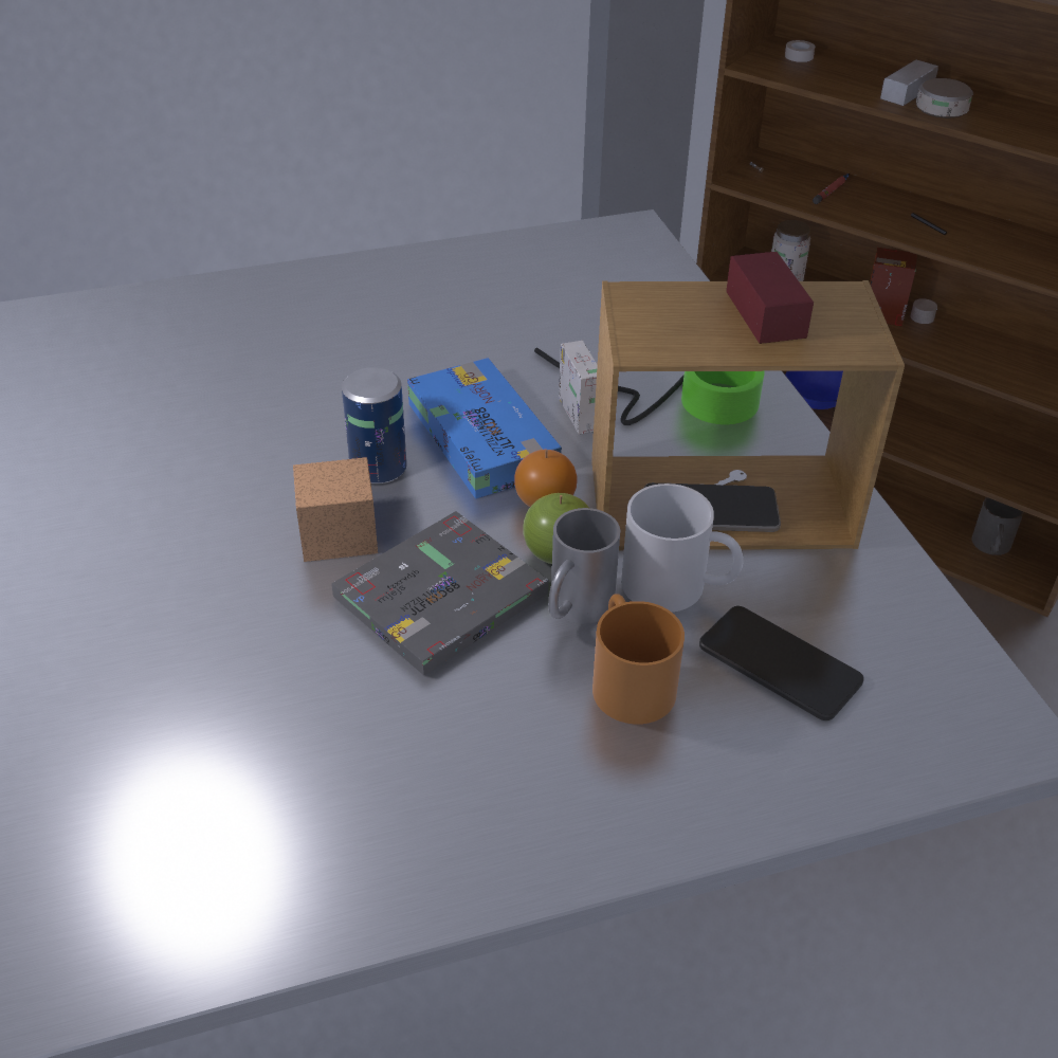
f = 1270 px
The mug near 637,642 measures 0.08 m across.
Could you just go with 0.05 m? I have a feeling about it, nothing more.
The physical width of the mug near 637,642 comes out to 0.08 m.
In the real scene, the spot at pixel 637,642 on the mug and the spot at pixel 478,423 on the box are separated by 0.37 m, point to point.
